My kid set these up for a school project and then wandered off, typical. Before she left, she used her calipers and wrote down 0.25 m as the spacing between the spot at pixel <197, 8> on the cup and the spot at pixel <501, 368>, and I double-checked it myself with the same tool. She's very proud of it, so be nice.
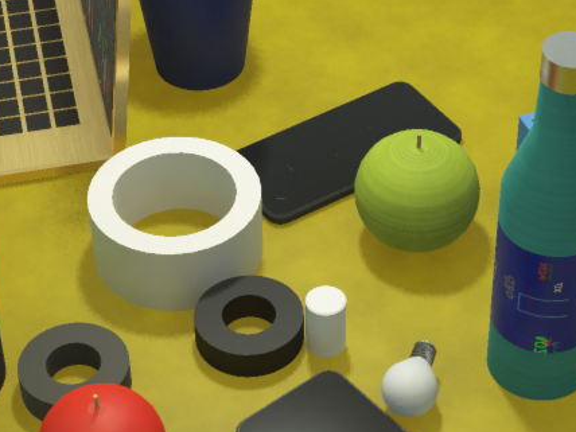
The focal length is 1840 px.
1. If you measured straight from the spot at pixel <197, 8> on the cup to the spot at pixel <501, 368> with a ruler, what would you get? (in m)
0.25 m
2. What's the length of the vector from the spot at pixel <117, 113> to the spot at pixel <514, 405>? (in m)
0.246 m
